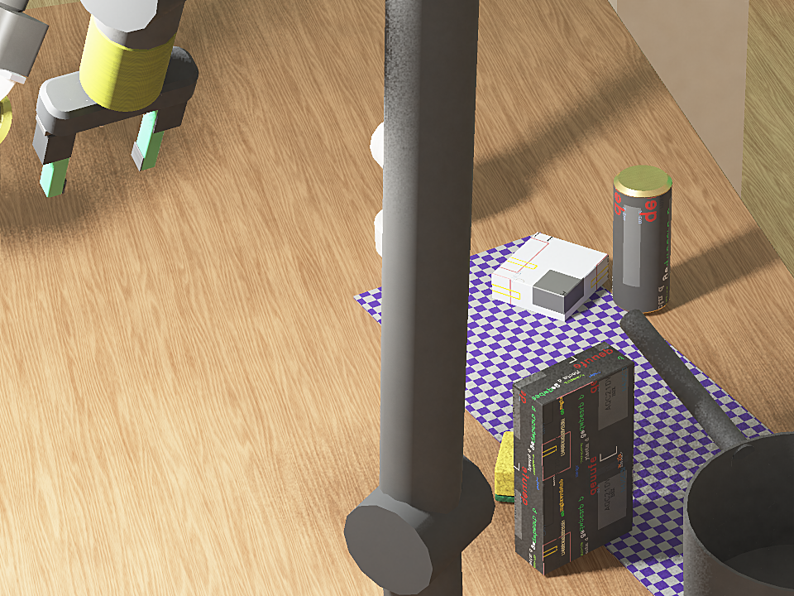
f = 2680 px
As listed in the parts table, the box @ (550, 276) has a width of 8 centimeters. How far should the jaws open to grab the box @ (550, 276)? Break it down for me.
Actual span ≈ 8.0 cm (from the question)
So the width is 8.0 cm.
